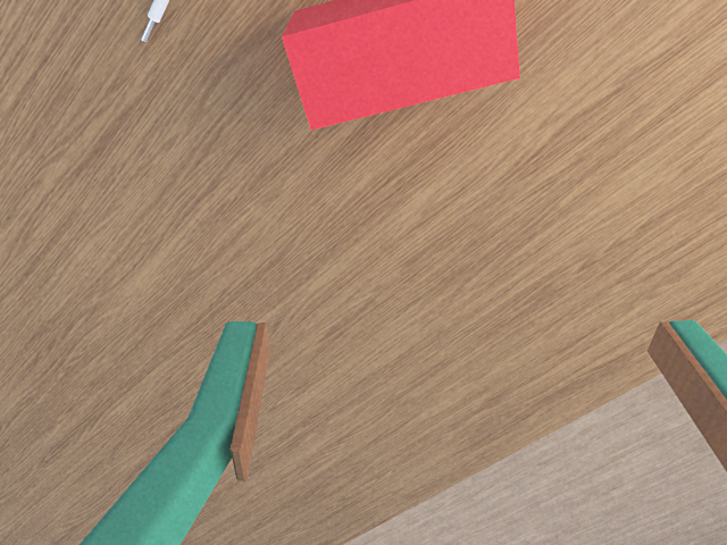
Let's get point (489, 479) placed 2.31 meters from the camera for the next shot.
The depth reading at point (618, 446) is 1.97 meters.
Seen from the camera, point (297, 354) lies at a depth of 0.57 meters.
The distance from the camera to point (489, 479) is 2.08 meters.
